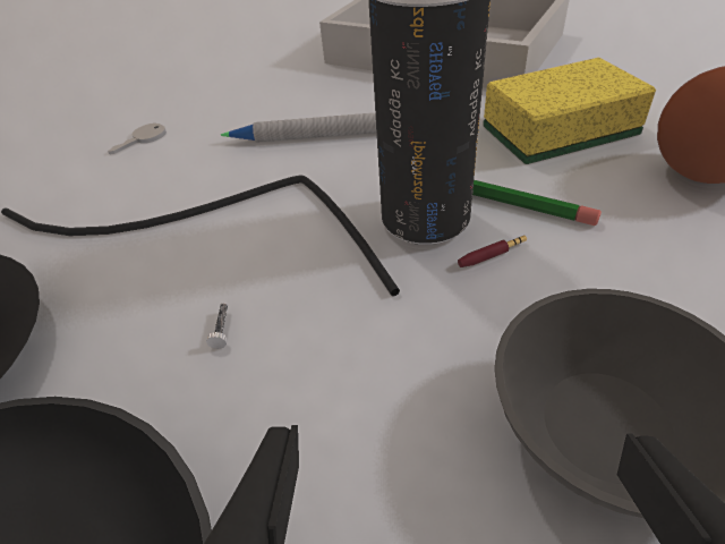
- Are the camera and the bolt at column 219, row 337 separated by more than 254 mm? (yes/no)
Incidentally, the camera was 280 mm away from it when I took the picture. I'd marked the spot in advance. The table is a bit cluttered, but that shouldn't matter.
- Yes
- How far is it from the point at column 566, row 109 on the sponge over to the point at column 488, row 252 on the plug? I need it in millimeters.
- 141 mm
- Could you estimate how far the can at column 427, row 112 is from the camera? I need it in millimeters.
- 267 mm
